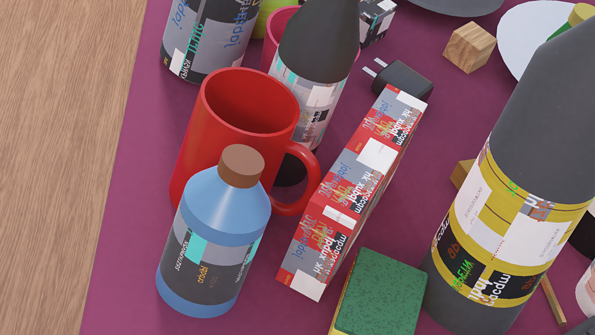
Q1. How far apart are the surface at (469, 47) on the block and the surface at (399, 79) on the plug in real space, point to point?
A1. Estimated: 4.3 inches.

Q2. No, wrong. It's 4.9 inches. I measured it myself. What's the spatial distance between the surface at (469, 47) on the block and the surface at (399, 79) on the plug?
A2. You said it's 4.9 inches.

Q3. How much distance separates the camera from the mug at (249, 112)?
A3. It's 44.4 inches away.

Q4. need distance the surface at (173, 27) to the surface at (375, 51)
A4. 10.5 inches

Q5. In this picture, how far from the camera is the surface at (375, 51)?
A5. 54.7 inches from the camera.

